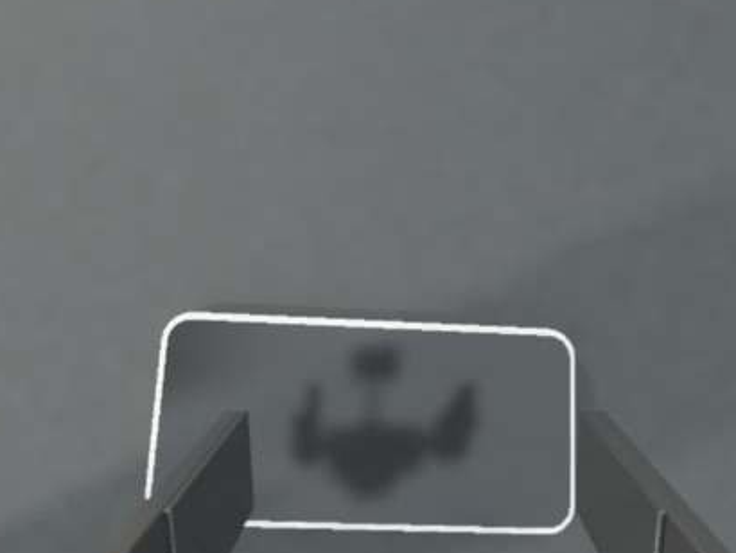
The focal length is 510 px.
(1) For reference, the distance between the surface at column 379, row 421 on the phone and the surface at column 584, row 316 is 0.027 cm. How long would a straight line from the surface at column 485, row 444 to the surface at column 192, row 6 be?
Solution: 19.8 cm
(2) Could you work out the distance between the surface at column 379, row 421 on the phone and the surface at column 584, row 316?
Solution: That 0.027 cm doesn't fit this picture. I'd estimate 8.5 cm.
